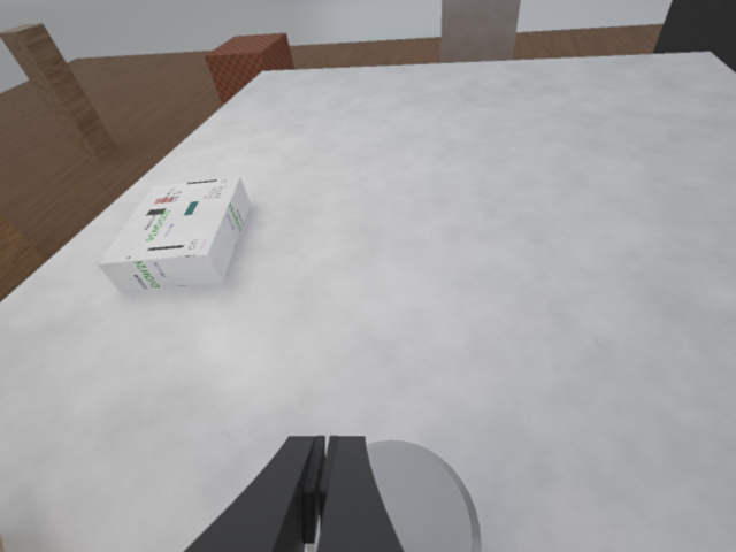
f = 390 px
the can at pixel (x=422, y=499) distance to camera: 16.9 centimetres
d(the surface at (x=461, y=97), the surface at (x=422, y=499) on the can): 73.4 centimetres
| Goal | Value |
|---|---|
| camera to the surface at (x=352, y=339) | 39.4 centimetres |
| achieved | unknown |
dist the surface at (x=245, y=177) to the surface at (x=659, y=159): 59 centimetres
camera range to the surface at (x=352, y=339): 36.8 centimetres
